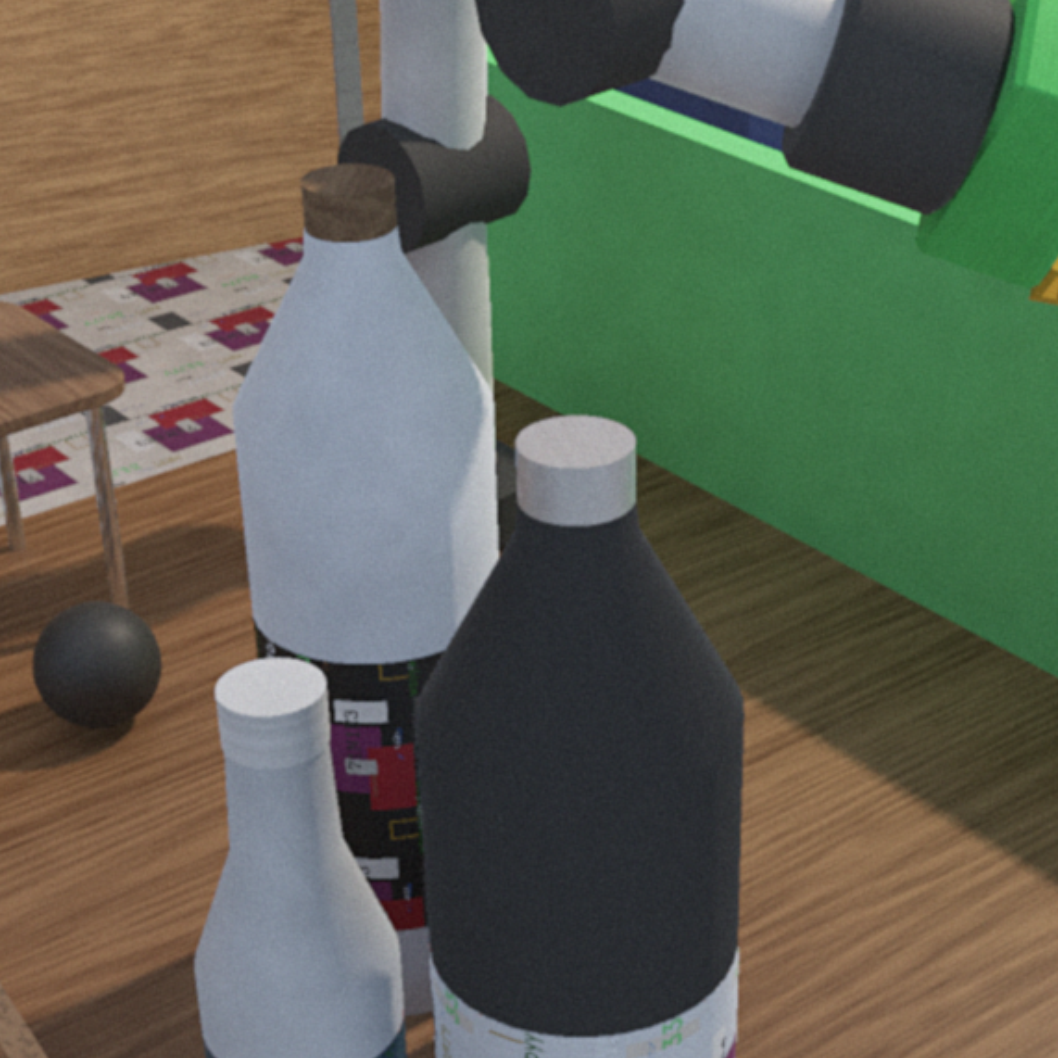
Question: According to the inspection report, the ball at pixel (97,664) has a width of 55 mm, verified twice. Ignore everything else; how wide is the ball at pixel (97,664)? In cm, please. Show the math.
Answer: True size = 5.5 cm (your figure)
So the width is 5.5 cm.
